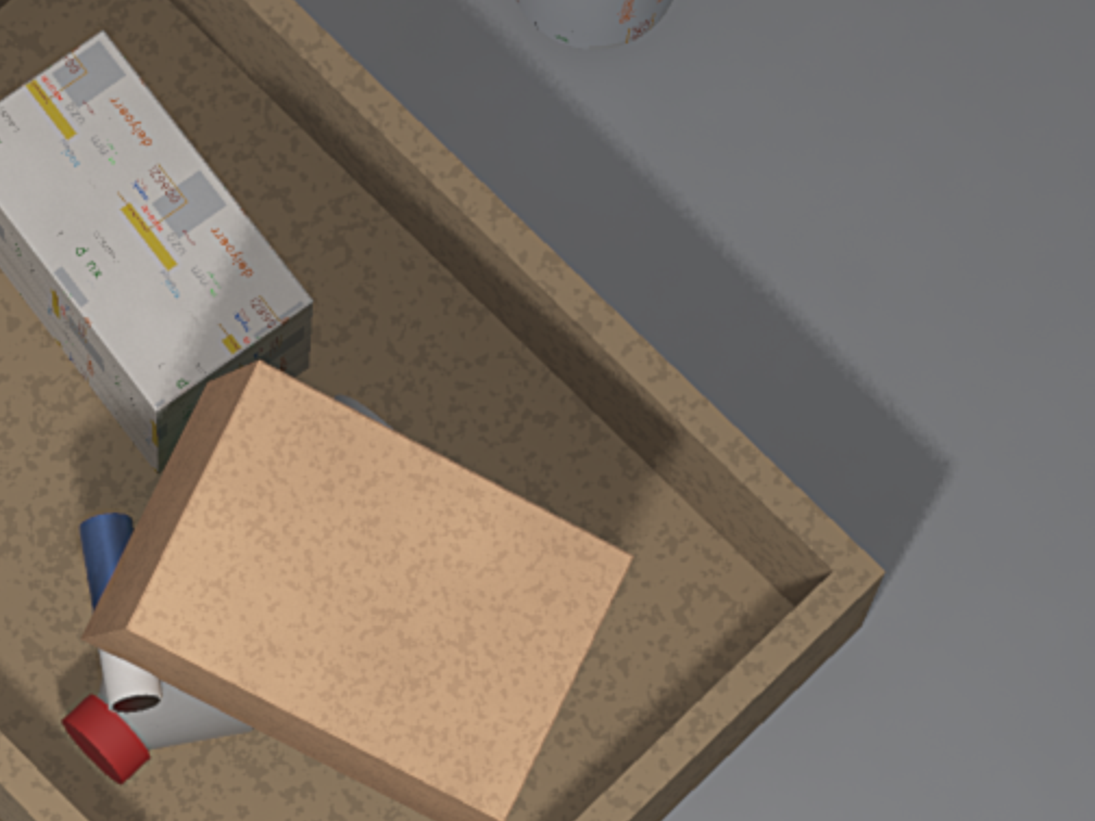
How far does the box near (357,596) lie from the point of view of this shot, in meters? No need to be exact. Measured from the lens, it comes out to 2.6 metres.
2.6 metres
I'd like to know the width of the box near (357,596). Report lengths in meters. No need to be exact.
0.2 metres
